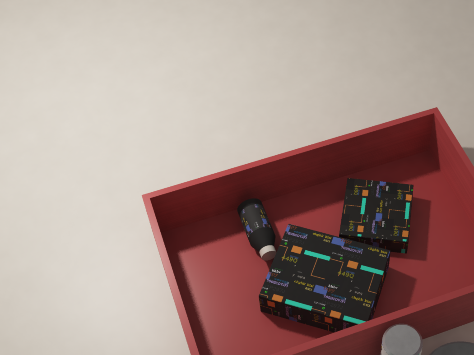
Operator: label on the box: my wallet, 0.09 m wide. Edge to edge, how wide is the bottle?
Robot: 0.05 m
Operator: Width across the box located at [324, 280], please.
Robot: 0.2 m
